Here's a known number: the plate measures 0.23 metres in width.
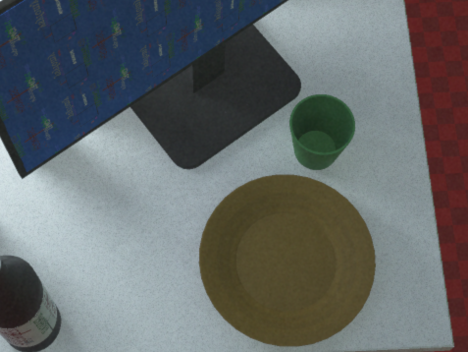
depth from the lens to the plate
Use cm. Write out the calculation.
Actual span = 23.0 cm (your figure)
Opposite edges: (199, 260), (375, 260)
Span in pixels = 375 − 199 = 176 px
Focal length ≈ 990 px
Depth = focal length × actual span / span in pixels = 990 × 23.0 / 176 = 129.4 cm
